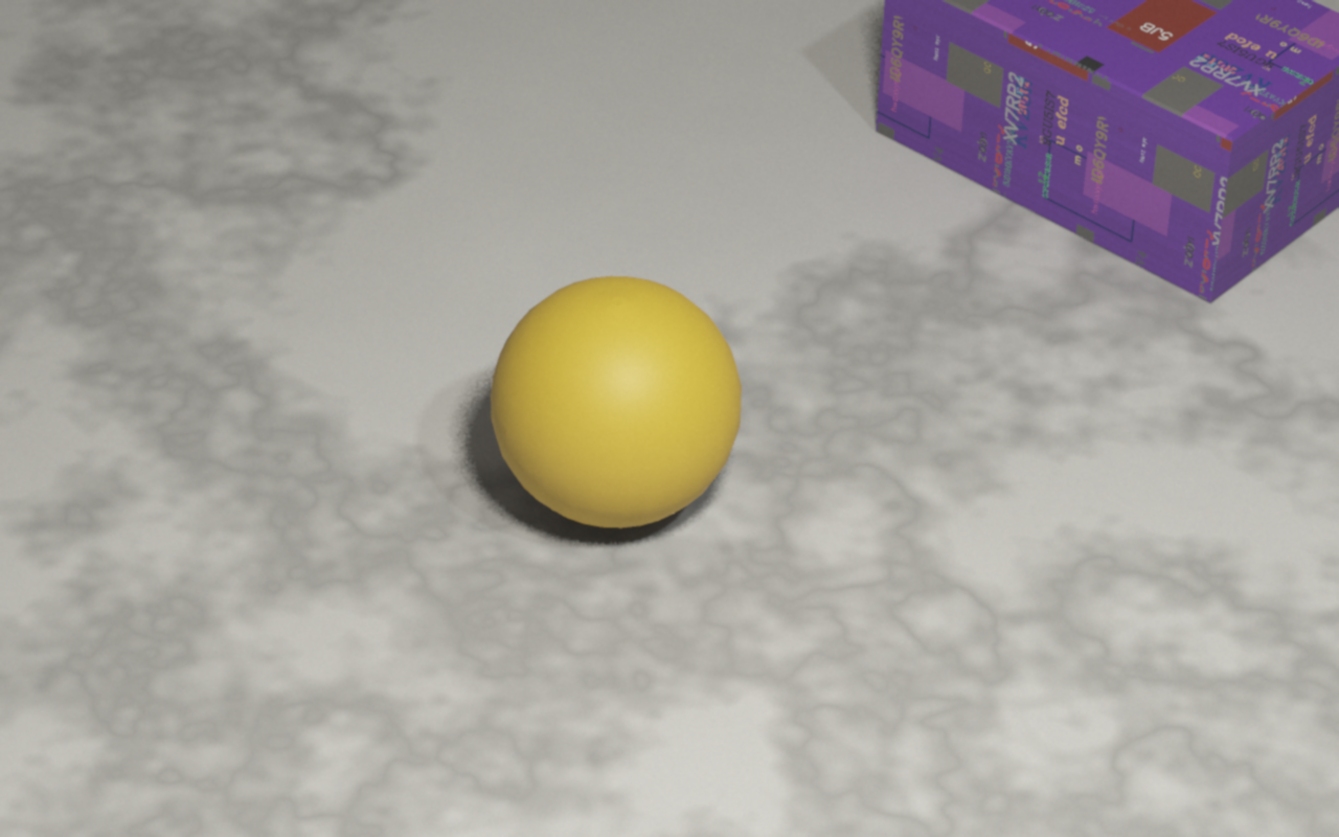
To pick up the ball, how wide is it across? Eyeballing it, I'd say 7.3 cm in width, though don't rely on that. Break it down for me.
Distance from the camera ≈ 106.5 cm
Opposite edges: (491, 401), (741, 401)
Apparent size = 741 − 491 = 250 px
Focal length ≈ 4060 px
True size = distance from the camera × apparent size / focal length = 106.5 × 250 / 4060 = 6.6 cm
